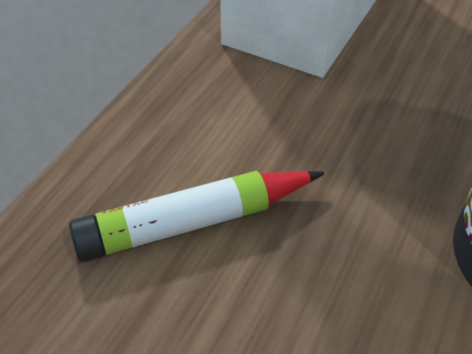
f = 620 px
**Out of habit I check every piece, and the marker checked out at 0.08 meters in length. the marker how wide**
0.012 meters.

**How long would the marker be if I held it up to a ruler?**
0.08 meters.

